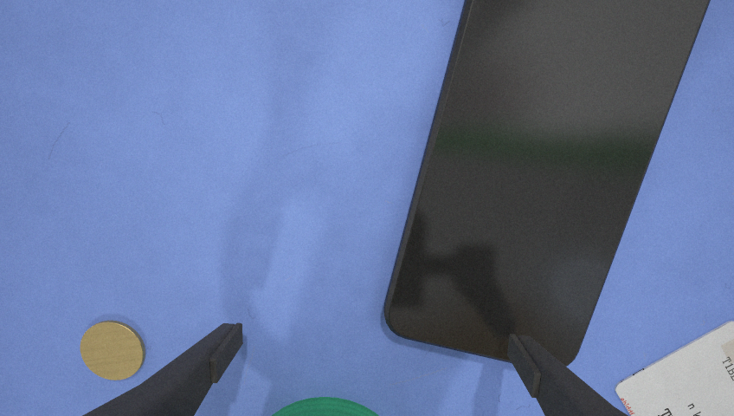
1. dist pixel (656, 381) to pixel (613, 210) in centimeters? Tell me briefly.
The distance is about 7.9 centimetres.
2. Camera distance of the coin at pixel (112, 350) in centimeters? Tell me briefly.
15 centimetres.
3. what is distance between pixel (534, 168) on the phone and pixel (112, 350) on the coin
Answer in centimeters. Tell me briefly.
Around 17.8 centimetres, point to point.
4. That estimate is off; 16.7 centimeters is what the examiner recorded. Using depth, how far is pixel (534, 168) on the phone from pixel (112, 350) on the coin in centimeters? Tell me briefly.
Straight line: 16.7 centimetres.
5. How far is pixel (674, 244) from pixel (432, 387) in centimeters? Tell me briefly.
It comes to 10.3 centimetres.
